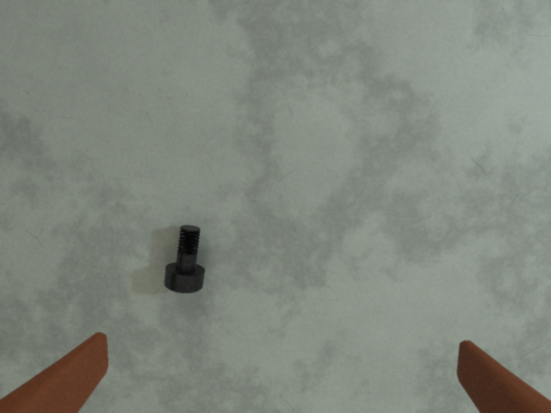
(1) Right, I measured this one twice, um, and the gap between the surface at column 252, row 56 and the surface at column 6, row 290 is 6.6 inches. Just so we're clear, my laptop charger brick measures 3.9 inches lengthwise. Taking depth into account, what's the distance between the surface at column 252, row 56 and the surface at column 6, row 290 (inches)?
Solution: 6.6 inches
